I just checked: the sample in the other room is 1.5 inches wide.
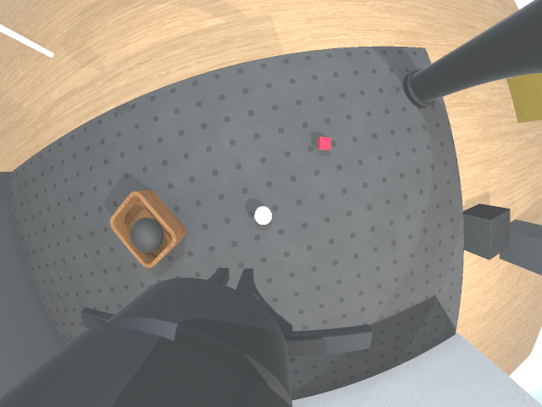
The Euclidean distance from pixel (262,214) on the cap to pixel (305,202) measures 3.5 inches.
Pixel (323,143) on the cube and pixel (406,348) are 23.8 inches apart.
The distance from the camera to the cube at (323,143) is 16.5 inches.
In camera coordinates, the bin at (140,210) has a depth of 17.2 inches.
